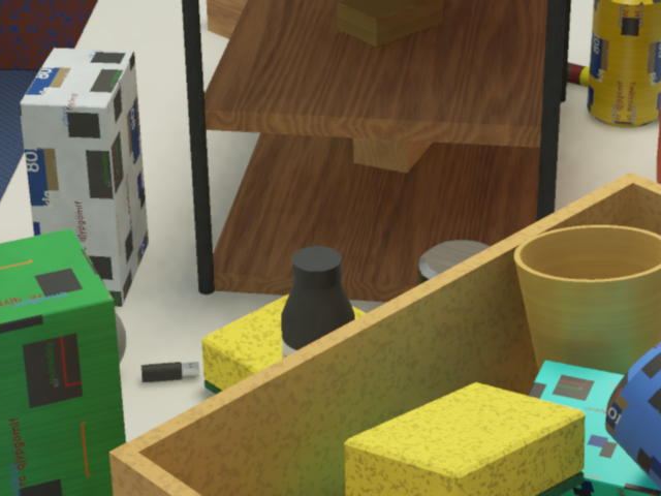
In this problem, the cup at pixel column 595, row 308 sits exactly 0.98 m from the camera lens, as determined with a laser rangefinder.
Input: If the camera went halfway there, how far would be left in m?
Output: 0.49 m
